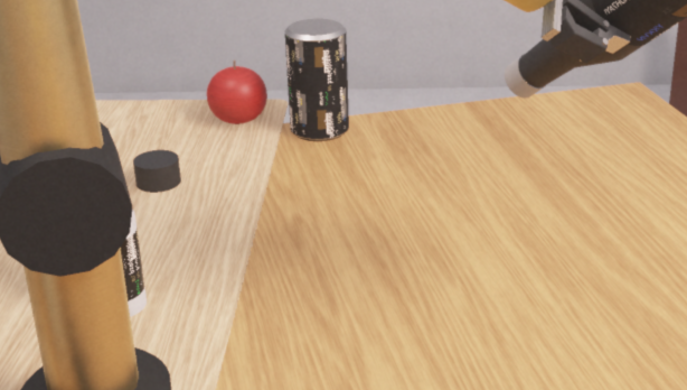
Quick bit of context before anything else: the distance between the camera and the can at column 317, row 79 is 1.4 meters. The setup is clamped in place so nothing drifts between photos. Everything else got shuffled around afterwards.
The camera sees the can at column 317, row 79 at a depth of 1.4 meters.
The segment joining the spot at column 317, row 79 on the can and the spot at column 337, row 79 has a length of 0.029 meters.
